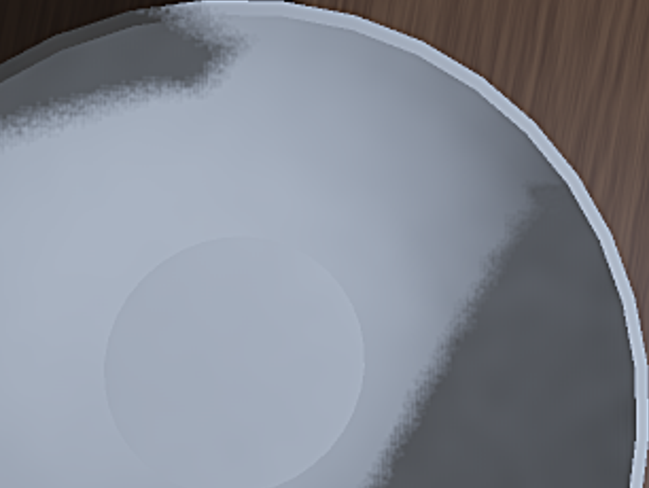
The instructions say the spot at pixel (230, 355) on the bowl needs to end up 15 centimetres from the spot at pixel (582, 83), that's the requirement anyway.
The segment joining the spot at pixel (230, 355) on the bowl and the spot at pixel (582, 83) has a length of 12.8 centimetres.
